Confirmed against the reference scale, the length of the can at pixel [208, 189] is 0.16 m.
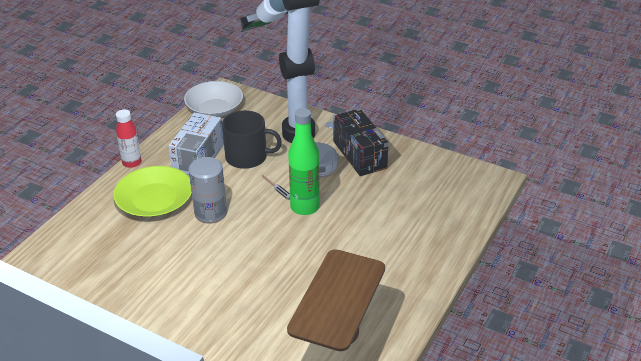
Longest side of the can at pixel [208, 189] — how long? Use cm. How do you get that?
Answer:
Real size ≈ 16.0 cm (as stated)
There's nothing to calculate: the length is 16.0 cm.
